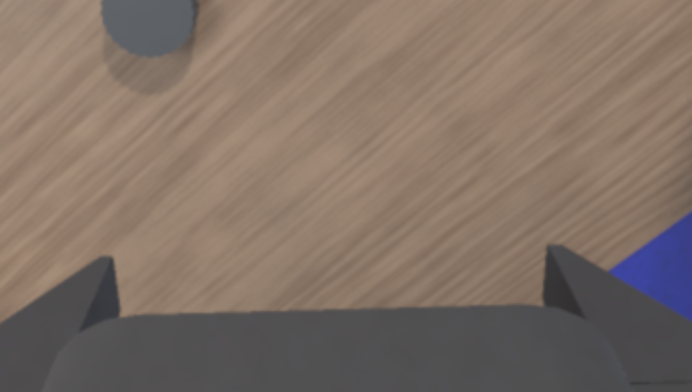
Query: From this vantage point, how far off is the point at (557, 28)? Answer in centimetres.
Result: around 32.9 centimetres
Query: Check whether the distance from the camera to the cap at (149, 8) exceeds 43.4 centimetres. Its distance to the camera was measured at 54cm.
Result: yes
